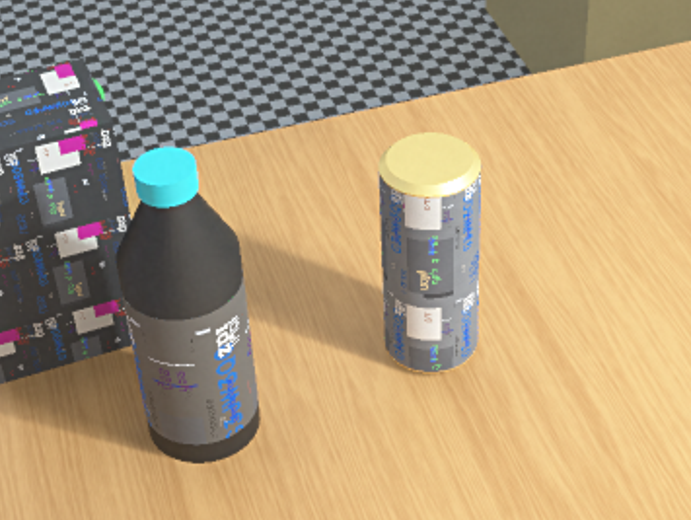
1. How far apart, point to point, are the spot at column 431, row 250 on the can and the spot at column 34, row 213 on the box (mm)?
Taking depth into account, the spot at column 431, row 250 on the can and the spot at column 34, row 213 on the box are 210 mm apart.
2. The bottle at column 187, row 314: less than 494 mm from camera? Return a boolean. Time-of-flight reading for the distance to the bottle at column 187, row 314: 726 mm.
false
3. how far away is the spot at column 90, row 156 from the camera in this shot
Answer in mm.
Relative to the camera, the spot at column 90, row 156 sits at a depth of 777 mm.
